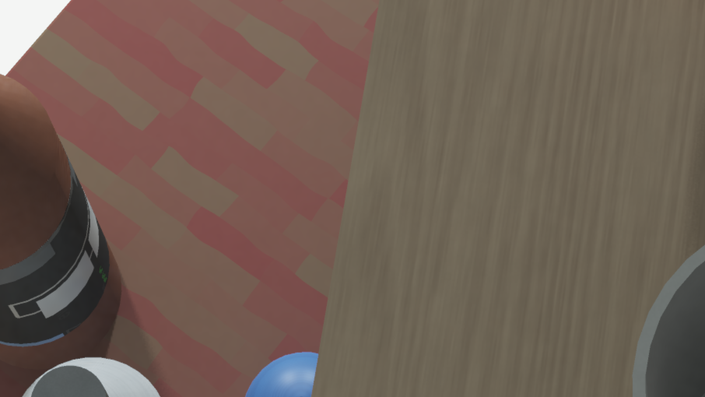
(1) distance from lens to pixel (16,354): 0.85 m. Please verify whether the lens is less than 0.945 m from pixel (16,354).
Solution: yes
